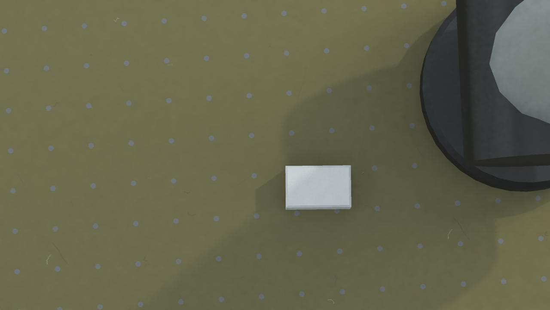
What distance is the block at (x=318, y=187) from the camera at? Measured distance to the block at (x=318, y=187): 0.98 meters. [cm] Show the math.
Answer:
Distance from the camera ~ 98.0 cm (given)
There's nothing to calculate: the depth is 98.0 cm.
